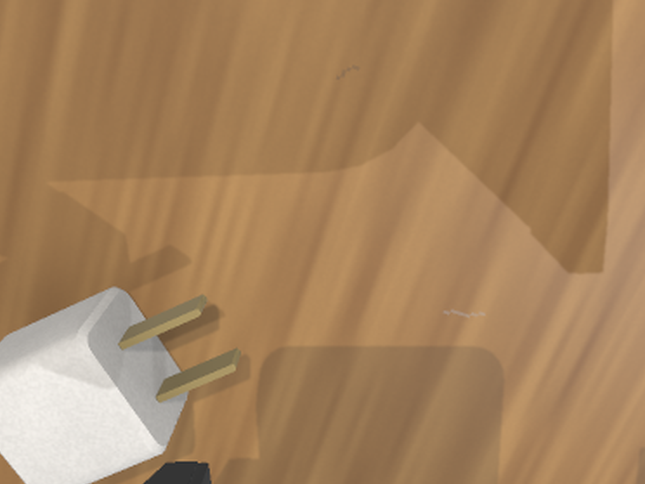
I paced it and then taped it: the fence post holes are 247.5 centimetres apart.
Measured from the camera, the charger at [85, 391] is 14.1 centimetres away.
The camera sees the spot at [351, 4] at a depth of 13.6 centimetres.
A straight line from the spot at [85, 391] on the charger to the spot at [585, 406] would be 10 centimetres long.
